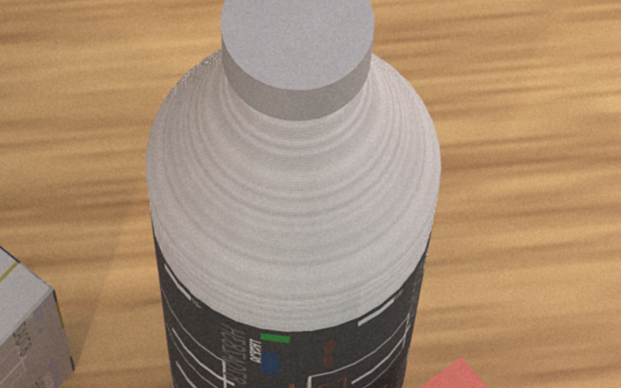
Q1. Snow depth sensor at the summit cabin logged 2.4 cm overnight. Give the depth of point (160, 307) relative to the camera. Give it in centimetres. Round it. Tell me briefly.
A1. Point (160, 307) is at a depth of 58 cm.

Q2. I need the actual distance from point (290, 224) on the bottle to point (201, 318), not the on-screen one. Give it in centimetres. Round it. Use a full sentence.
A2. Between point (290, 224) on the bottle and point (201, 318), the distance is 5 cm.

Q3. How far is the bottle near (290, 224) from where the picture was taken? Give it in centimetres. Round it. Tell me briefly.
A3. The bottle near (290, 224) sits 42 cm from the camera.

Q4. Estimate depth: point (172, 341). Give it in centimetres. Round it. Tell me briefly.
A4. Measured from the camera, point (172, 341) is 51 cm away.

